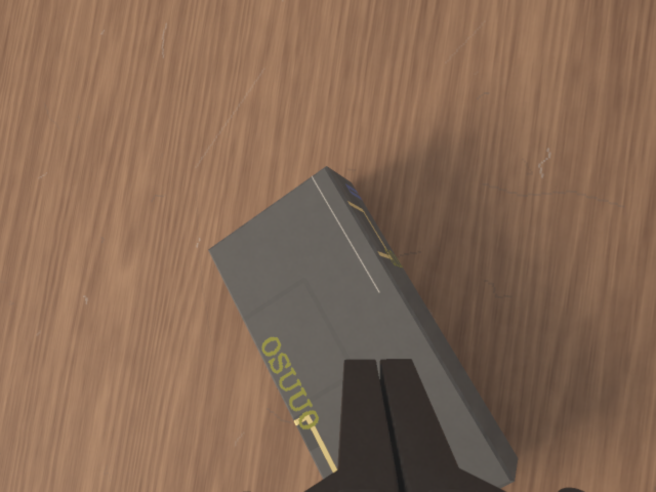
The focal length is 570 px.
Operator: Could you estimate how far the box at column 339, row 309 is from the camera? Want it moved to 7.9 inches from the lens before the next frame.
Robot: around 6.3 inches
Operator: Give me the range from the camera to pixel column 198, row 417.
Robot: around 7.8 inches
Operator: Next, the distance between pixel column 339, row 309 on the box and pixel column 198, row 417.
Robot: around 3 inches
